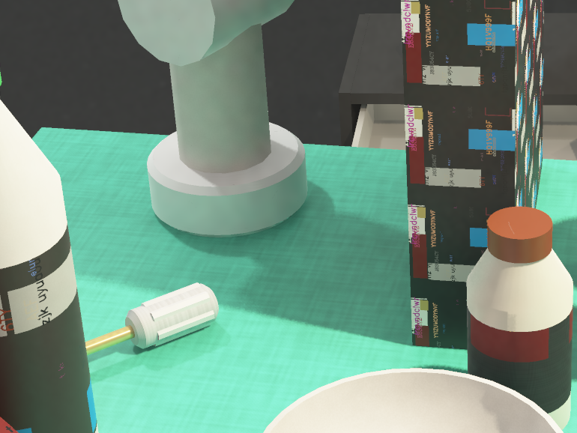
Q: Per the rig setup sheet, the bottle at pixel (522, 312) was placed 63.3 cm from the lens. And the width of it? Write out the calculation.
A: Distance from the camera = 63.3 cm (given)
Edge pixels: (467, 318), (572, 318)
Span in the image = 572 − 467 = 105 px
Focal length ≈ 1570 px
True span = distance from the camera × span in the image ÷ focal length = 63.3 × 105 ÷ 1570 = 4.2 cm
